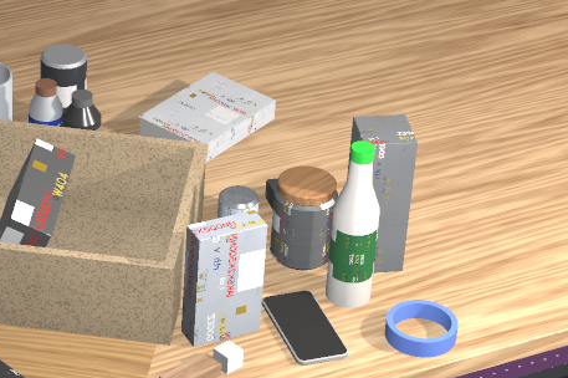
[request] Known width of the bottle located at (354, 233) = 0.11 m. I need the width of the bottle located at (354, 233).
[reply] 0.11 m
